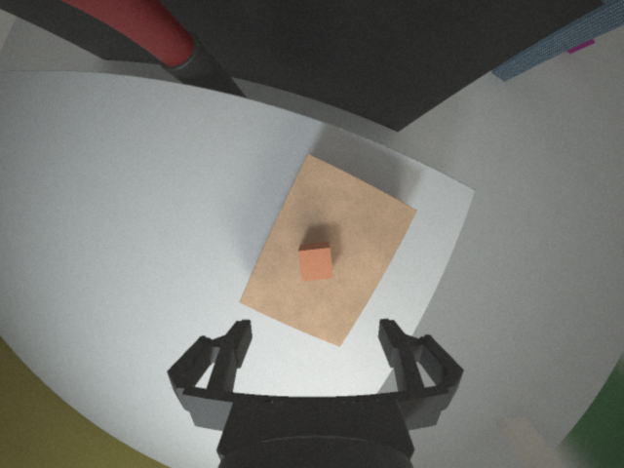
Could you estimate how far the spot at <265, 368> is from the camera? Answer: 485 mm
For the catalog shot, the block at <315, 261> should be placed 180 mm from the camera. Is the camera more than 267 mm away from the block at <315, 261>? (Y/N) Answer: Y
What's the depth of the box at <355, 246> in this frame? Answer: 352 mm
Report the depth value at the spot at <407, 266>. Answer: 446 mm
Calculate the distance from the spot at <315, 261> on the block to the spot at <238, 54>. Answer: 990 mm
